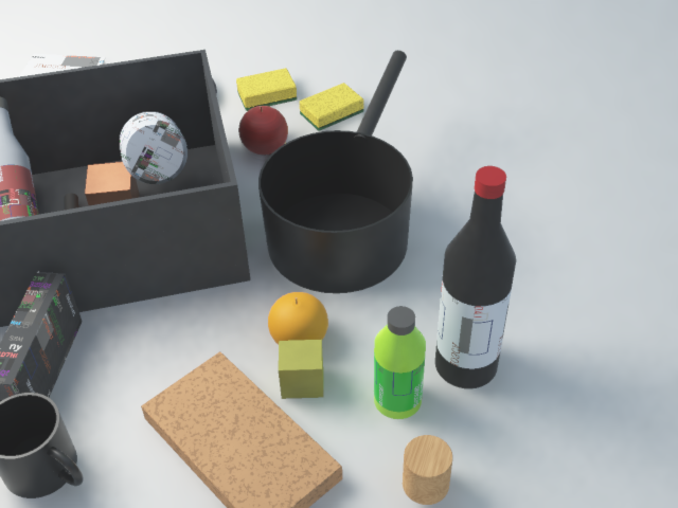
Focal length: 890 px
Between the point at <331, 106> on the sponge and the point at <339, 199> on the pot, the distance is 7.7 inches.
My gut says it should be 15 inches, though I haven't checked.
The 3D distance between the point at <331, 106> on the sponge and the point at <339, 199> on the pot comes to 7.7 inches.
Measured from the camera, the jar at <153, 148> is 46.4 inches away.
